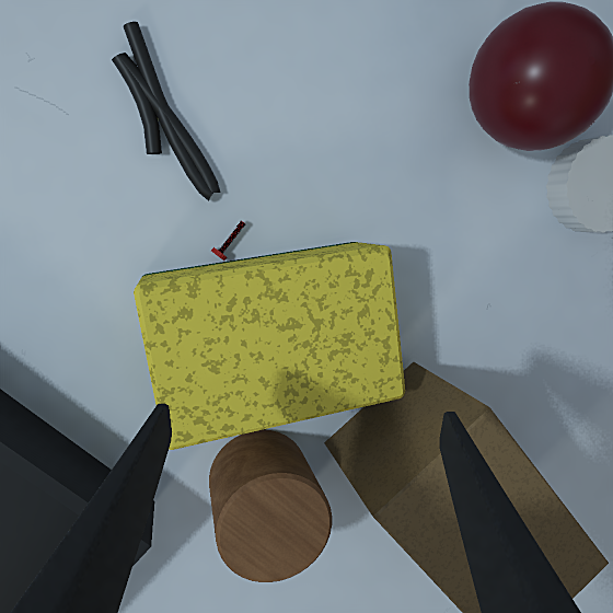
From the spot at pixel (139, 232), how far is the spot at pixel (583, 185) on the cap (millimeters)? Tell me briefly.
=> The distance is about 205 millimeters.
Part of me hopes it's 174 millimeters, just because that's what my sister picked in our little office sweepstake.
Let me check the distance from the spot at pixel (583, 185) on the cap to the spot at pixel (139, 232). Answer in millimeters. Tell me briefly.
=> About 205 millimeters, straight-line.
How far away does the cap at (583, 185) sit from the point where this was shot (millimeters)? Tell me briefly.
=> About 249 millimeters from the camera.
